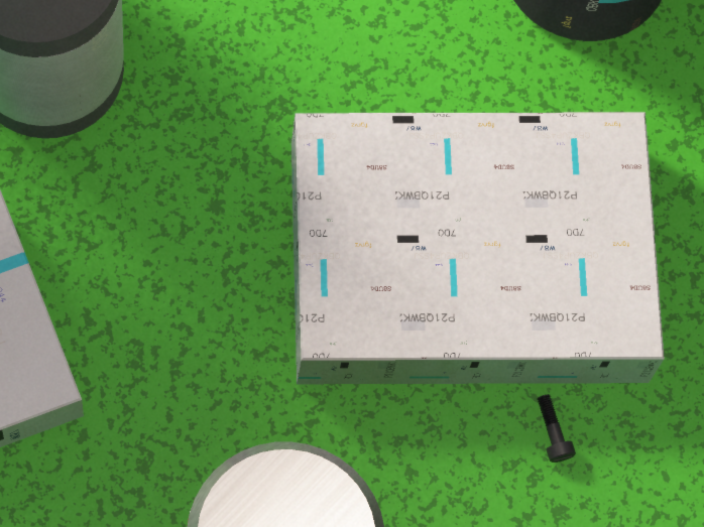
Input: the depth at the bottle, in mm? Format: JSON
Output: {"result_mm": 1017}
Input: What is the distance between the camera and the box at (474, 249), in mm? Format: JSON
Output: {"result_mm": 1067}
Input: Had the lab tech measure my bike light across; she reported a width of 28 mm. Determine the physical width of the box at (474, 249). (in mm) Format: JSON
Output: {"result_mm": 150}
